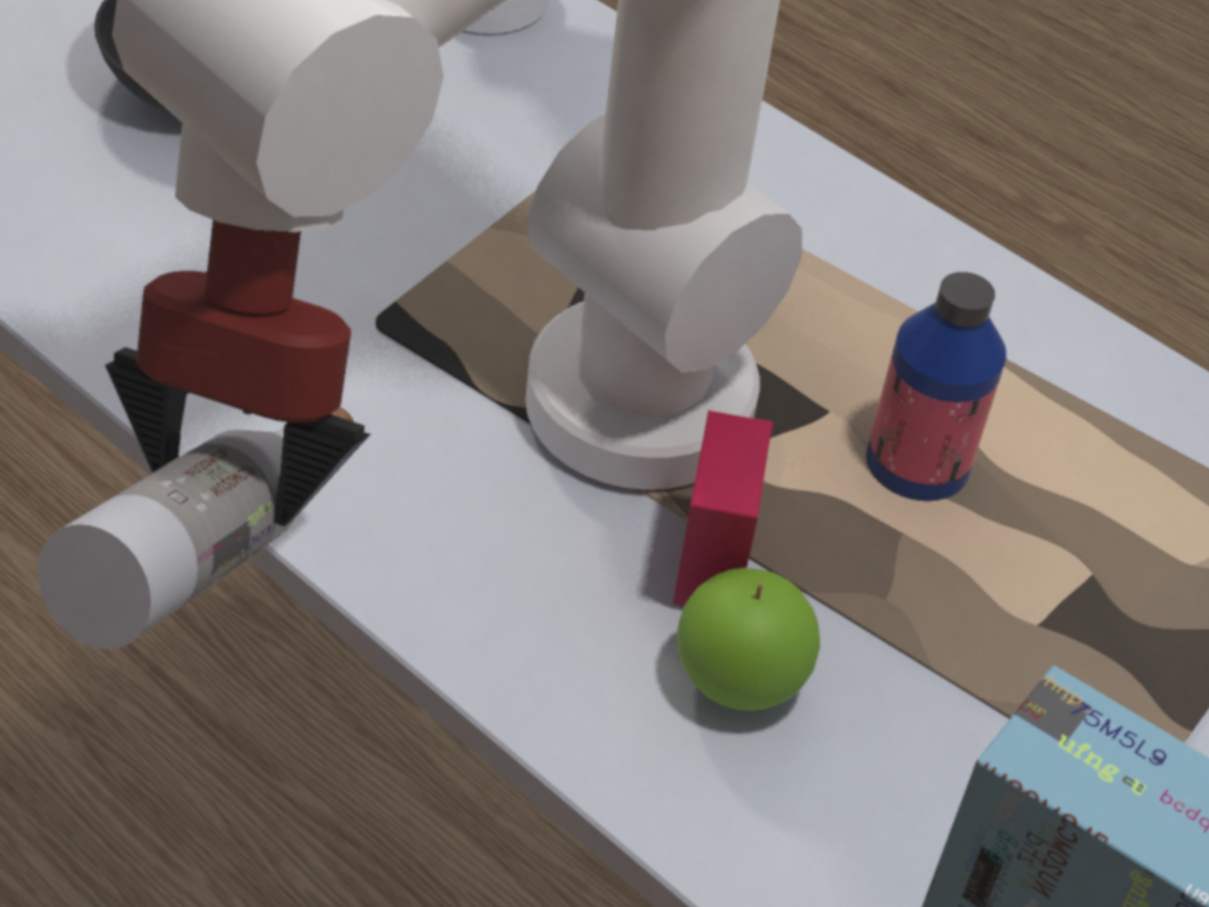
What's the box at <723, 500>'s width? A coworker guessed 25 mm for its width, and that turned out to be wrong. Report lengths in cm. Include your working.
Depth ~ 114.1 cm
Endpoints: (691, 507), (757, 519)
Span in pixels = sqrt((757 - 691)**2 + (519 - 507)**2) = 67 px
Focal length ~ 2190 px
True span = depth * span in pixels / focal length = 114.1 * 67 / 2190 = 3.5 cm
